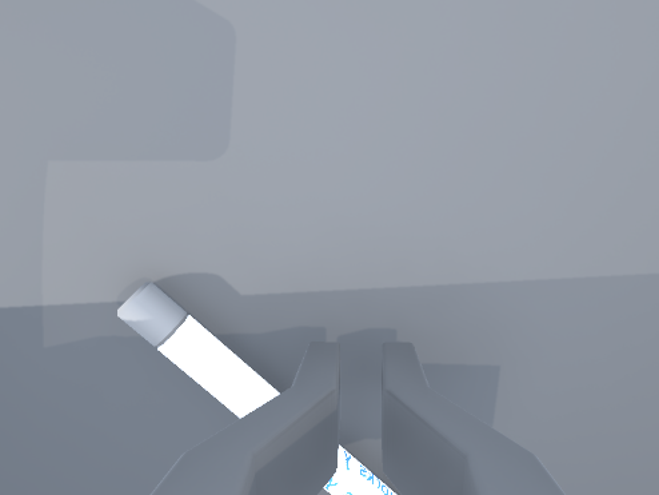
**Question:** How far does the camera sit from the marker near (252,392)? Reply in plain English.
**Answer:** In camera coordinates, the marker near (252,392) has a depth of 14.4 cm.

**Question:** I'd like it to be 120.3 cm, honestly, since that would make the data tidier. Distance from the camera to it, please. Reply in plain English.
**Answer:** Seen from the camera, the marker near (252,392) lies at a depth of 14.4 cm.

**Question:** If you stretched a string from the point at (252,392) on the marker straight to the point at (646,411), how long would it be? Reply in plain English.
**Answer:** As the crow flies, the point at (252,392) on the marker to the point at (646,411) is 11.2 cm.

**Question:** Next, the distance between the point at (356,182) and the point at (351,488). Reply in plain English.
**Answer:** Taking depth into account, the point at (356,182) and the point at (351,488) are 8.8 cm apart.

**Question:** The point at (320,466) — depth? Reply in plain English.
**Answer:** The point at (320,466) has a depth from the camera of 11.6 cm.

